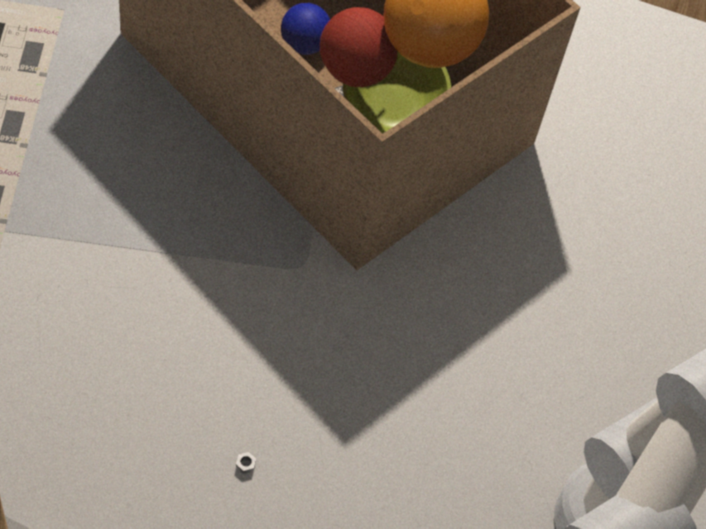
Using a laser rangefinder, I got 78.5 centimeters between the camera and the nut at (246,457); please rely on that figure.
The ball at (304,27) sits 90.5 centimeters from the camera.
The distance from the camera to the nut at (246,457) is 78.5 centimeters.
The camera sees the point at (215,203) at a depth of 86.9 centimeters.
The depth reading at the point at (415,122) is 76.4 centimeters.
